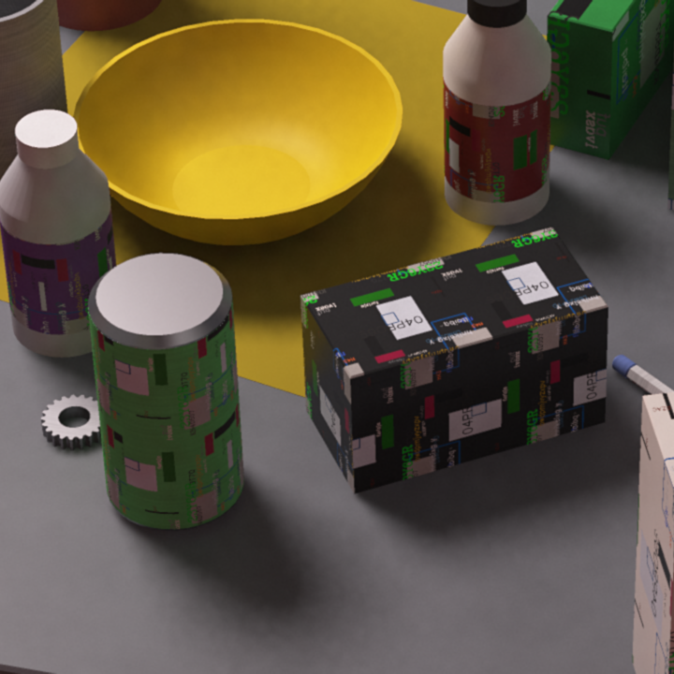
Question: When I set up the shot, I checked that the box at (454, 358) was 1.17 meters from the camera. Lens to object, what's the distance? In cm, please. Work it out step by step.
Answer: Depth ≈ 117.0 cm (from the question)
There's nothing to calculate: the depth is 117.0 cm.
